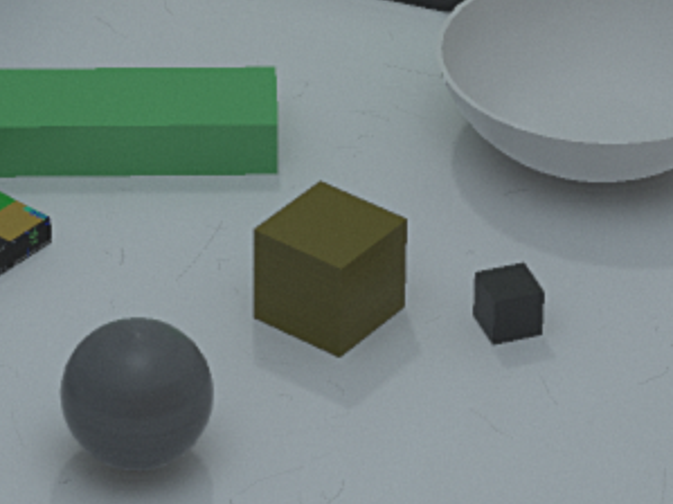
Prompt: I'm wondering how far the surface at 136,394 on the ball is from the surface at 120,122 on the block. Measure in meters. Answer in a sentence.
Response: From the surface at 120,122 on the block to the surface at 136,394 on the ball it is 0.25 m.

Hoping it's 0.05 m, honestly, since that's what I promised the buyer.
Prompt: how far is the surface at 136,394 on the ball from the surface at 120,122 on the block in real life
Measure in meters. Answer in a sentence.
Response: Measured point to point, the surface at 120,122 on the block and the surface at 136,394 on the ball are 0.25 m apart.

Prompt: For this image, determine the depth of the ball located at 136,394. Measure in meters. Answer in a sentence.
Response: The camera sees the ball located at 136,394 at a depth of 1.57 m.

